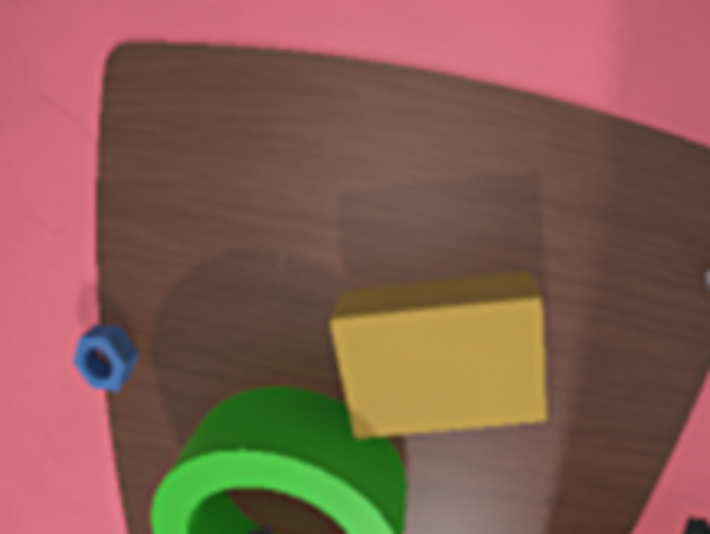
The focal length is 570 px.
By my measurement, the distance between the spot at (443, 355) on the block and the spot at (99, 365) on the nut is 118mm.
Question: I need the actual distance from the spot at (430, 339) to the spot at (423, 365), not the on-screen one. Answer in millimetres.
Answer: about 8mm

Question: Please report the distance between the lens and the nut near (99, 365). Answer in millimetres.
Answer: about 181mm

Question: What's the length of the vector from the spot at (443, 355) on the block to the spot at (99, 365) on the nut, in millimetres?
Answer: 118mm

